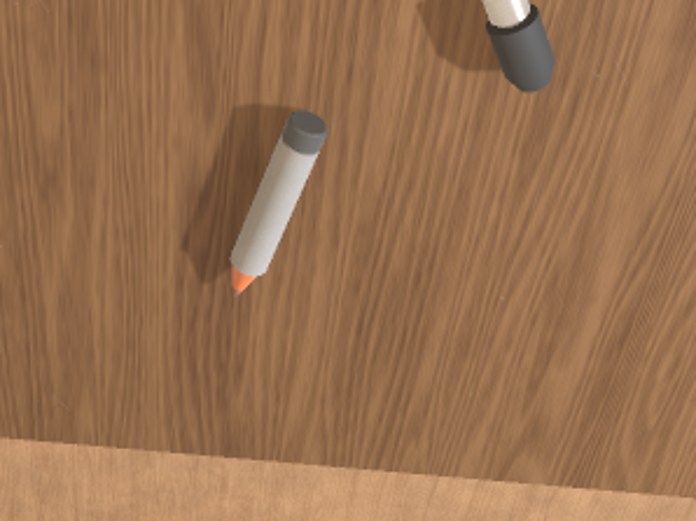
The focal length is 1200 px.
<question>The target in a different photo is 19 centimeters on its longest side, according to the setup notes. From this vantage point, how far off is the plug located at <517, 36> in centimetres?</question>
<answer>40 centimeters</answer>
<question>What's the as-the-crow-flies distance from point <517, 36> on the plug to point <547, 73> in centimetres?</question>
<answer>2 centimeters</answer>
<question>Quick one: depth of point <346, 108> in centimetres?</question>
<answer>44 centimeters</answer>
